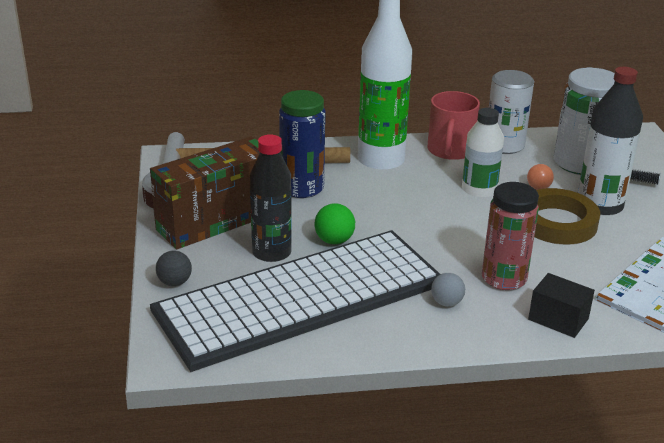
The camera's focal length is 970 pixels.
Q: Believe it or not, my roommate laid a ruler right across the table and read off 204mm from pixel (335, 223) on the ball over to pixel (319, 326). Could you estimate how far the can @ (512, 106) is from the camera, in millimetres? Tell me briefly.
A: 1778mm from the camera.
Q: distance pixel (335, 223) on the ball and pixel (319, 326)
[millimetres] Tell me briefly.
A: 204mm
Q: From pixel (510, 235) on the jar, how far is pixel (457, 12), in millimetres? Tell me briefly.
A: Straight line: 3394mm.
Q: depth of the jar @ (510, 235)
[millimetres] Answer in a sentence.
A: The depth is 1414mm.
